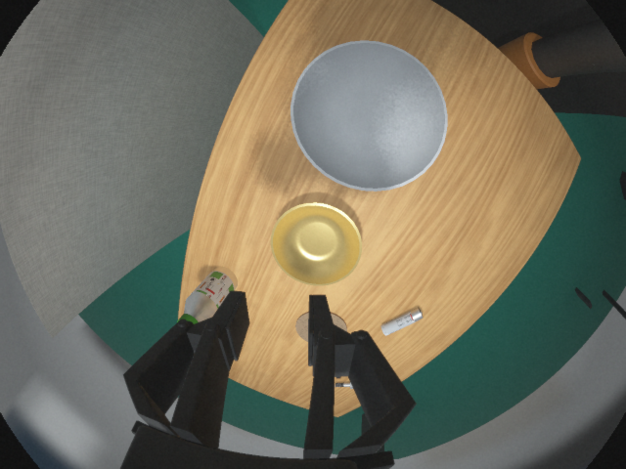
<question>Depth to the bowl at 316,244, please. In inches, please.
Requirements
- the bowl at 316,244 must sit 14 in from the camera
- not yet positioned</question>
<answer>12</answer>
